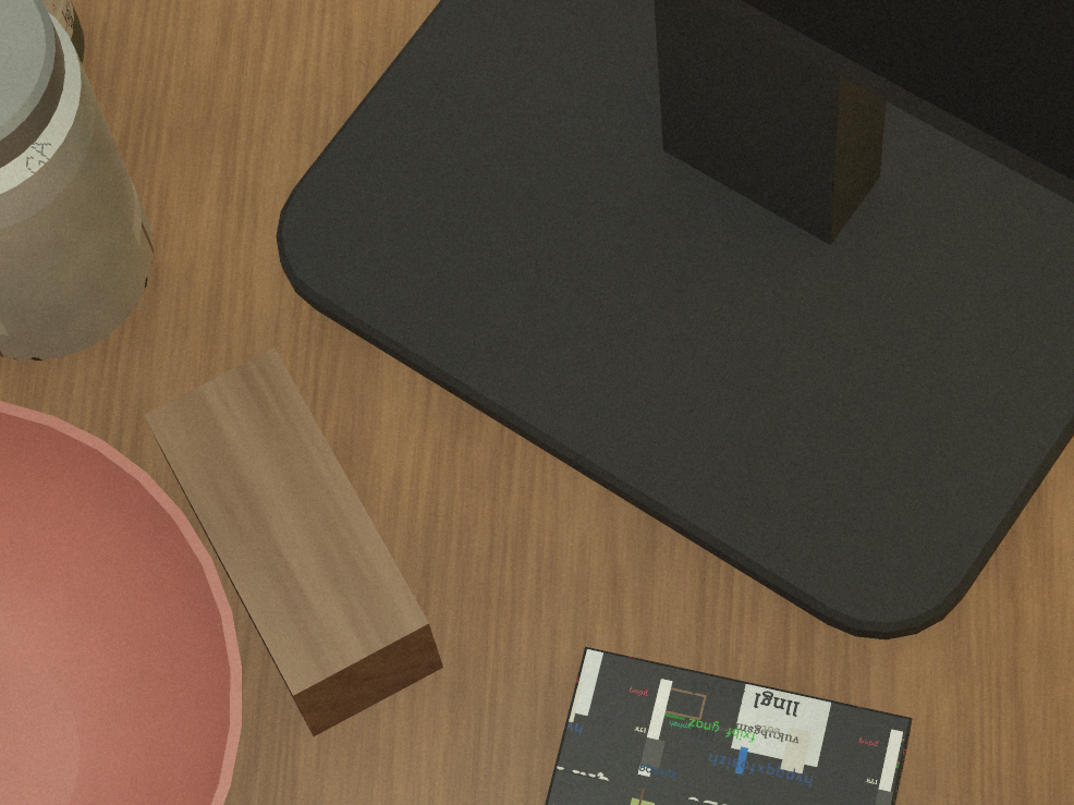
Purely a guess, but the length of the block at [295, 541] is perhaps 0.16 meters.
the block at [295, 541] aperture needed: 0.04 meters
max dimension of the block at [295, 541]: 0.1 meters
